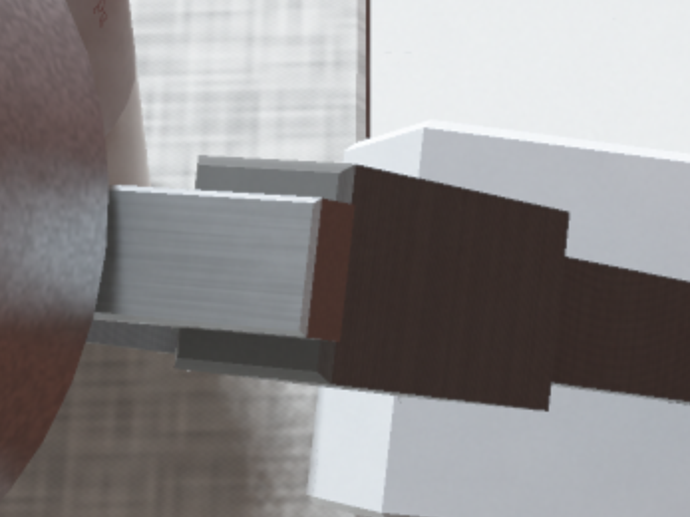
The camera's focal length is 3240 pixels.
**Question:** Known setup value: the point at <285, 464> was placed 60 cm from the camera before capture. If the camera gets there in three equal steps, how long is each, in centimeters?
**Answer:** 20

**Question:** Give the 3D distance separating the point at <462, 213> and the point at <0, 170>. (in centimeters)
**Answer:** 4.6

